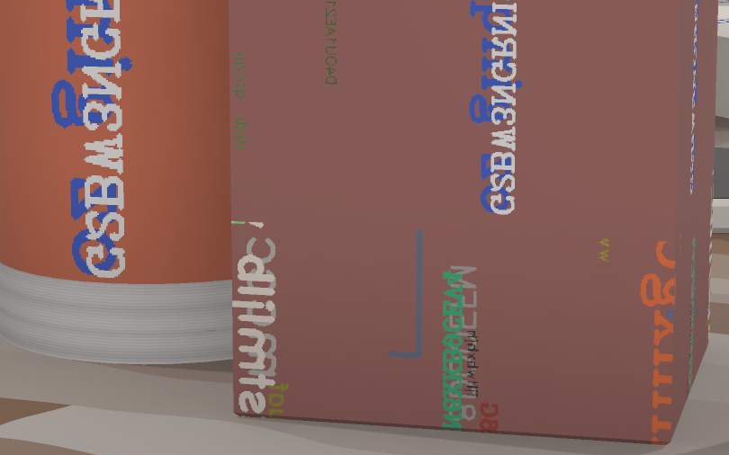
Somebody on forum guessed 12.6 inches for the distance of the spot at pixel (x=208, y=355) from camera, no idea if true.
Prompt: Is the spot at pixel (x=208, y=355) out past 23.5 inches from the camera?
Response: No

